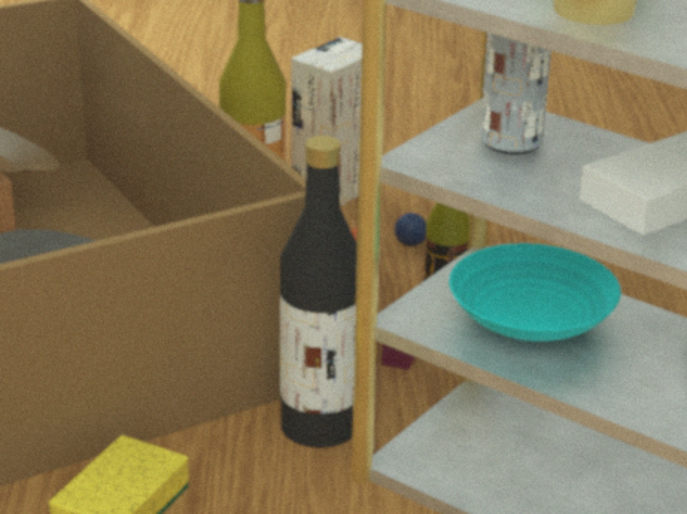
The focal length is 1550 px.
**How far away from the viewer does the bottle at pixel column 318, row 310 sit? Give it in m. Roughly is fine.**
around 1.4 m

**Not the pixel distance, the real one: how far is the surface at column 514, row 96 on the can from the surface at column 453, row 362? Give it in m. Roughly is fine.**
around 0.2 m

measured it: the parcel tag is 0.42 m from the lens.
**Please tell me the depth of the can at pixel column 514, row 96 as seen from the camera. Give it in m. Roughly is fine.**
around 1.3 m

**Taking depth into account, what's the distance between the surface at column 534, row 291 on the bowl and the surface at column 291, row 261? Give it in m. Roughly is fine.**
around 0.2 m

